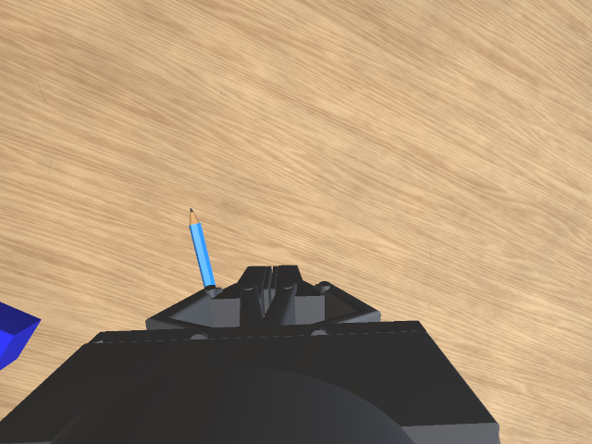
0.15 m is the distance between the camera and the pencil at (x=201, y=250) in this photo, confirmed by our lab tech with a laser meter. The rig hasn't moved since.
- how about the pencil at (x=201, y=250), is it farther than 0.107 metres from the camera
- Yes
